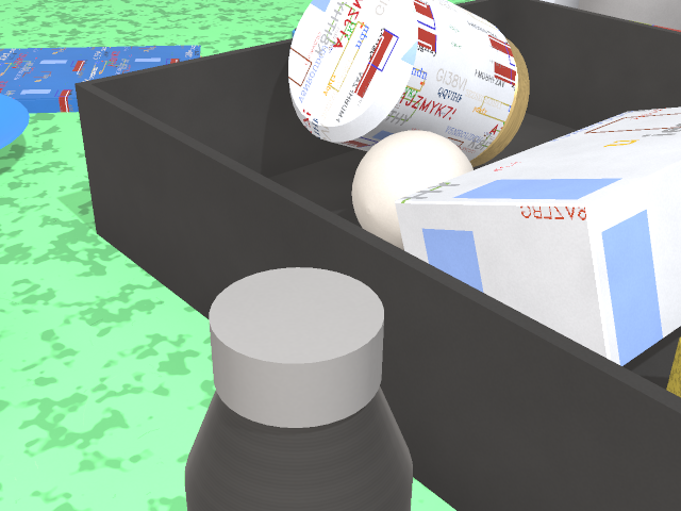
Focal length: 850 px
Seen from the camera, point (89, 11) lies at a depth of 0.799 m.
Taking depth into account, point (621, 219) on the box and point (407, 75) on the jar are 0.135 m apart.
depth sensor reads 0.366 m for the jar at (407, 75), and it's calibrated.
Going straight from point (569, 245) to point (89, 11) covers 0.656 m.
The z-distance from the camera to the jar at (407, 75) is 0.366 m.
